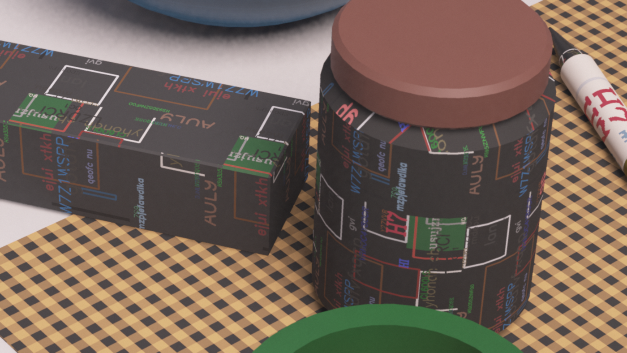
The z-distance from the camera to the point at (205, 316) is 672 millimetres.
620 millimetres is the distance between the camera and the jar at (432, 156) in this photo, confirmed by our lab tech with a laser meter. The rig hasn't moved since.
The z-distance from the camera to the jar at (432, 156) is 620 millimetres.
